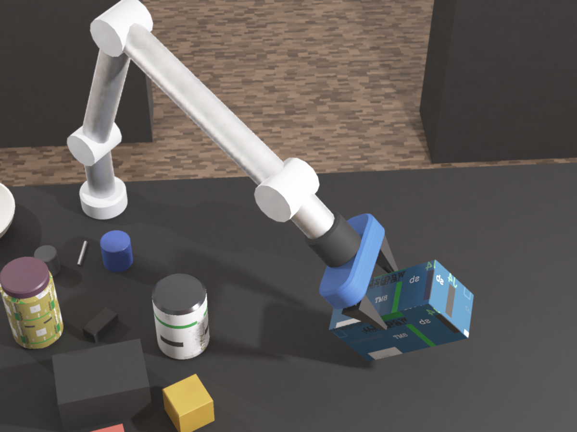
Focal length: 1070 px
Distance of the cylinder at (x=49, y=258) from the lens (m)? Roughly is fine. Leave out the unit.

1.6

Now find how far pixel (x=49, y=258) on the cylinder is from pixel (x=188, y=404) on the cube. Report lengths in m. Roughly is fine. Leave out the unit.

0.3

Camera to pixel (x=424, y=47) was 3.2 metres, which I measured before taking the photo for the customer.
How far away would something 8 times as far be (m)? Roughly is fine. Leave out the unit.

25.6

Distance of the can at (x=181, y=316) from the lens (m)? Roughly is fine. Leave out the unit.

1.4

